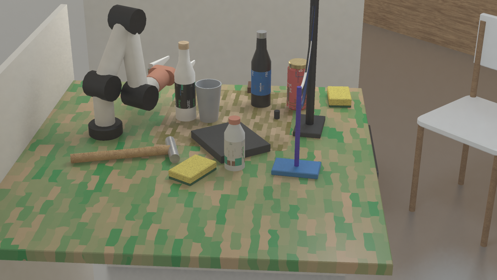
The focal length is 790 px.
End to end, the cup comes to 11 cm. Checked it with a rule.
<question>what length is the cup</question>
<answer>11 cm</answer>
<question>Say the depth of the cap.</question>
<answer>~197 cm</answer>
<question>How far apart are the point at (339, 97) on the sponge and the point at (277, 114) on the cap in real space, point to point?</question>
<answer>~19 cm</answer>
